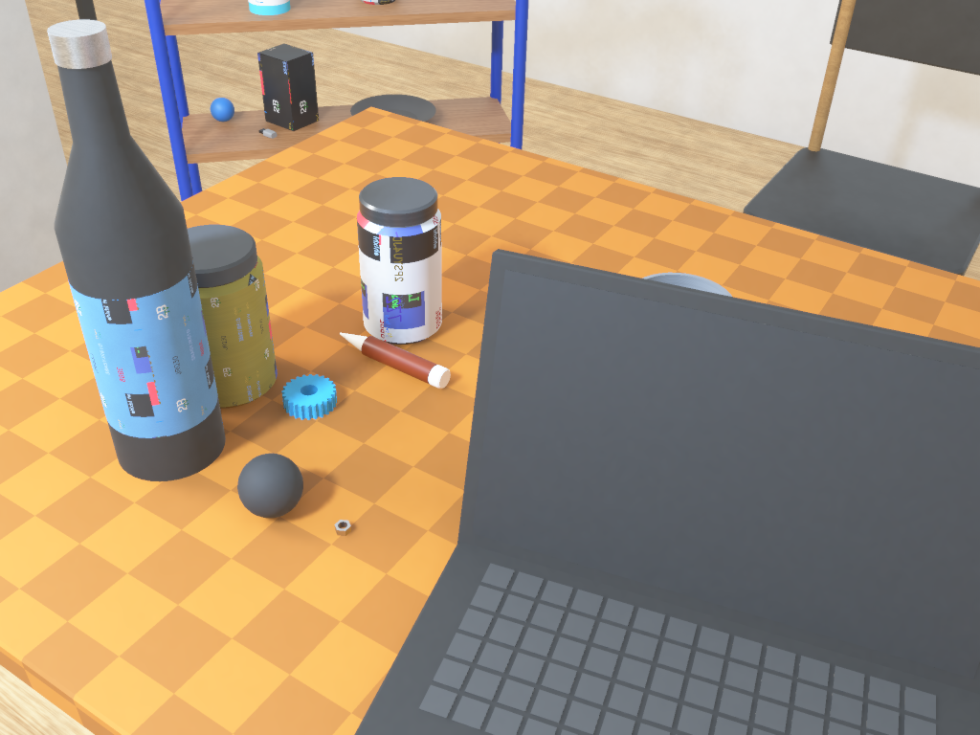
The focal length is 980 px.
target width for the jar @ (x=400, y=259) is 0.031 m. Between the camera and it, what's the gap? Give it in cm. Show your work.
Real size: about 6.4 cm
Endpoints: (359, 261), (440, 260)
Apparent size = sqrt((440 - 359)^2 + (261 - 260)^2) = 81 px
Distance = focal length * real size / apparent size = 980 * 6.4 / 81 = 77.4 cm
